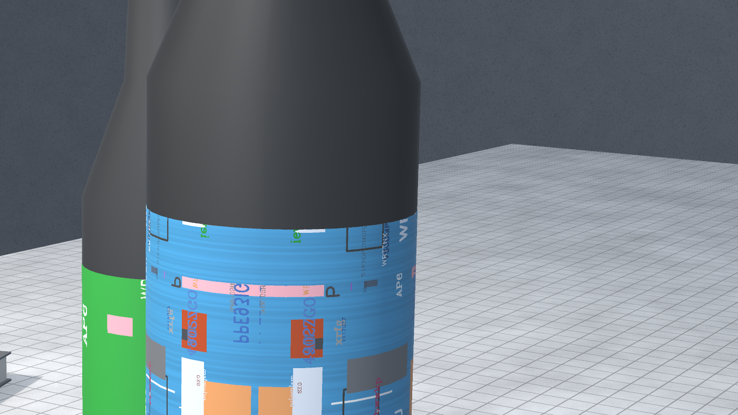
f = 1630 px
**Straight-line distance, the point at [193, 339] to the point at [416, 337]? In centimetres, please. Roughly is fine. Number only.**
51

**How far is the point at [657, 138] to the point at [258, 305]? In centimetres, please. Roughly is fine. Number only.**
338

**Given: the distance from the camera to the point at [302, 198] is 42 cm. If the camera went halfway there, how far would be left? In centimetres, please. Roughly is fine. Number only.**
21

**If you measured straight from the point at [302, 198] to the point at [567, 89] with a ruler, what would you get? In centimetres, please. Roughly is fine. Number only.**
341

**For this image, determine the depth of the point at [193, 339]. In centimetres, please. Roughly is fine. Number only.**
43

